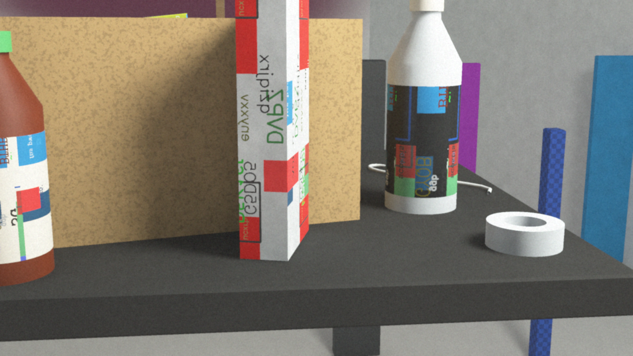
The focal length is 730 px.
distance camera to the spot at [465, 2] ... 429 cm
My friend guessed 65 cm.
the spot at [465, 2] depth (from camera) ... 429 cm
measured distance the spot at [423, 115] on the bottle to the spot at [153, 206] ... 24 cm
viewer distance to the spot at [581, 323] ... 261 cm
